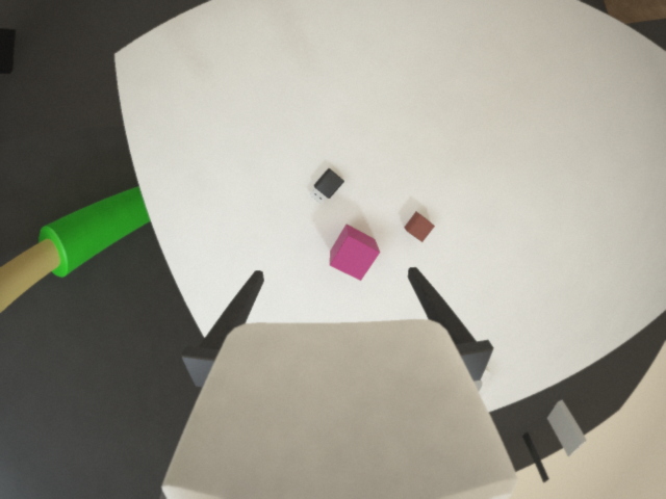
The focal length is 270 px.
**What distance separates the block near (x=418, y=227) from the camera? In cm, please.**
Approx. 25.7 centimetres.

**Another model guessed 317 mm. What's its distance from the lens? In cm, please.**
Approx. 25.7 centimetres.

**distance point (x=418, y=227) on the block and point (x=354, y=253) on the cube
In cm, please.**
Approx. 7.1 centimetres.

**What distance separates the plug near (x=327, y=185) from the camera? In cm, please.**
Approx. 24.8 centimetres.

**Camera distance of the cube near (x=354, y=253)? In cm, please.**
Approx. 24.7 centimetres.

